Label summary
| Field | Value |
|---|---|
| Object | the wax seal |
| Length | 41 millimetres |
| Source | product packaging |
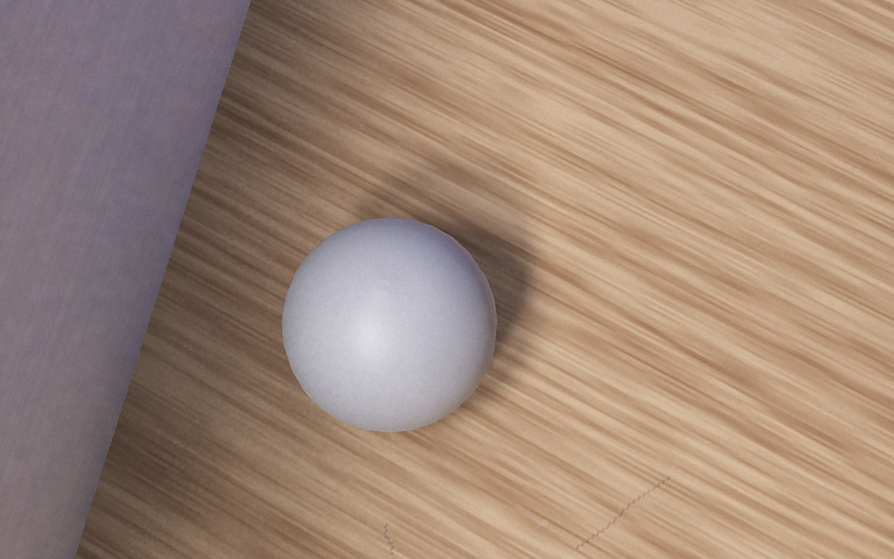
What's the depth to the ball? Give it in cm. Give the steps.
Physical size ≈ 5.5 cm
Edge pixels: (283, 313), (495, 336)
Size in the image = √((495 − 283)² + (336 − 313)²) = 213 px
Focal length ≈ 1350 px
Distance from the camera = focal length × physical size ÷ size in the image = 1350 × 5.5 ÷ 213 = 34.9 cm
